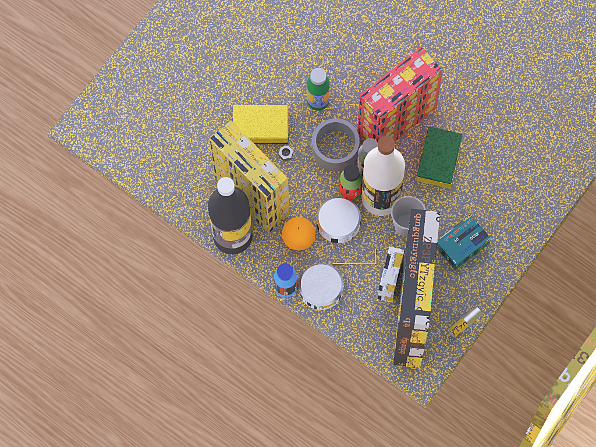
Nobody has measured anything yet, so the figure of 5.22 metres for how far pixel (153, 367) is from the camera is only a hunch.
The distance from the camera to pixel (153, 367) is 4.5 metres.
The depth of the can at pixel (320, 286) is 3.73 metres.
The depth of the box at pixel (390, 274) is 3.7 metres.
